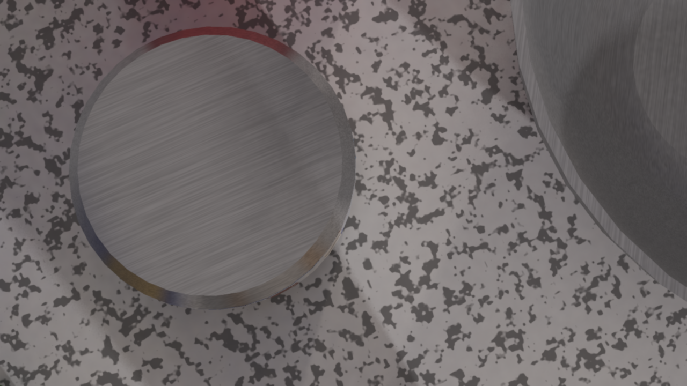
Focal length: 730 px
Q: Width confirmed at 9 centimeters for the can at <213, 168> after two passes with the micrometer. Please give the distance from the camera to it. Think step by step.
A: Physical size: about 9.0 cm (given)
Endpoints: (69, 168), (355, 168)
Apparent size = 355 - 69 = 286 px
Depth = focal length * physical size / apparent size = 730 * 9.0 / 286 = 23.0 cm
